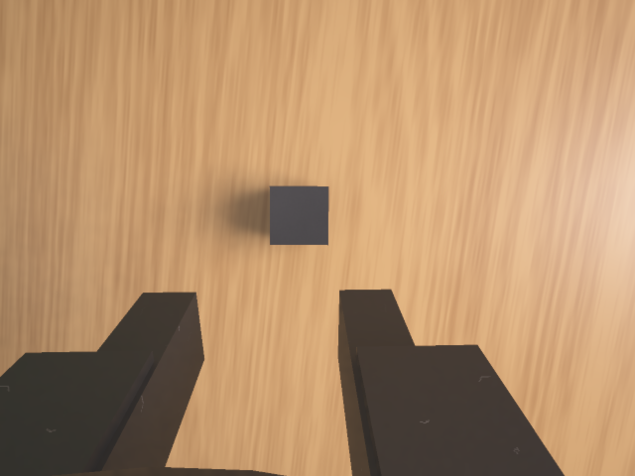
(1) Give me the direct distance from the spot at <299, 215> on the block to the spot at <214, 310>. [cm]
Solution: 7.9
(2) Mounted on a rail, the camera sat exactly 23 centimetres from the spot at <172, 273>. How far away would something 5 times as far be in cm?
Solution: 115
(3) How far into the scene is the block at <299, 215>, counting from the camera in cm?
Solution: 19.5
